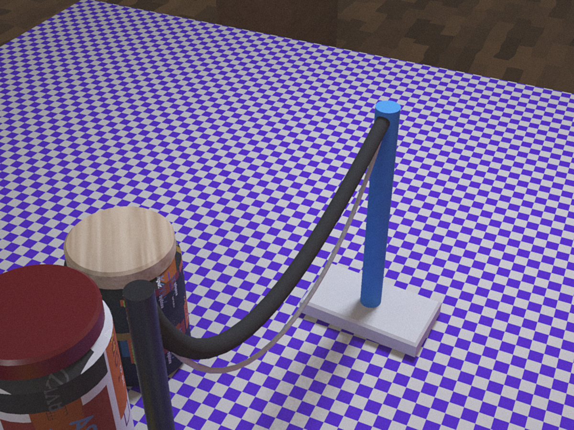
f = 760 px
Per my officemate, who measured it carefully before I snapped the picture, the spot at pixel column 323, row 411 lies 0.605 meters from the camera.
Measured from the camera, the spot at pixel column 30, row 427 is 0.456 meters away.
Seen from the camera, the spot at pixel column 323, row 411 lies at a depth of 0.605 meters.
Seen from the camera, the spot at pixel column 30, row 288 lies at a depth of 0.474 meters.
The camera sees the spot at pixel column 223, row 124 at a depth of 0.953 meters.
